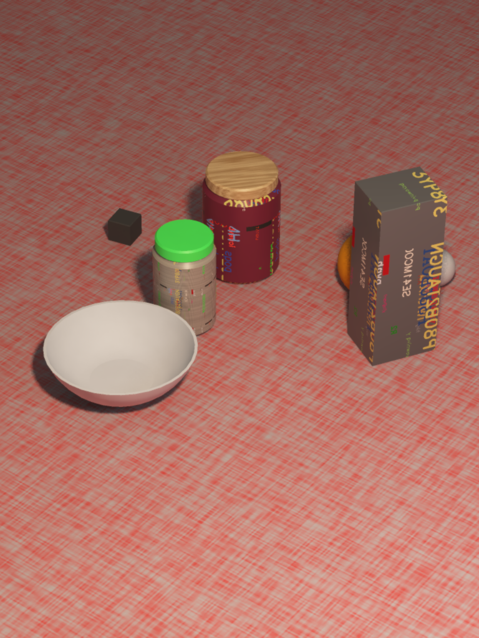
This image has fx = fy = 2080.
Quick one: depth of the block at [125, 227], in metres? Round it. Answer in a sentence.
Along the camera's viewing axis, the block at [125, 227] is 2.4 metres out.
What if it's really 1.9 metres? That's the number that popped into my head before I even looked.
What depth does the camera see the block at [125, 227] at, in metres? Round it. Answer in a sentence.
The block at [125, 227] is at a depth of 2.4 metres.
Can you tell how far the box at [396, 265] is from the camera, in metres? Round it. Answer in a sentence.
The box at [396, 265] is at a depth of 2.1 metres.
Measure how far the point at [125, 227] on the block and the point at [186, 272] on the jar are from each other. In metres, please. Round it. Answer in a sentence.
The 3D distance between the point at [125, 227] on the block and the point at [186, 272] on the jar comes to 0.2 metres.
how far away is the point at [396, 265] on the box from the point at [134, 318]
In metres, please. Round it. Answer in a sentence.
A straight line from the point at [396, 265] on the box to the point at [134, 318] would be 0.3 metres long.
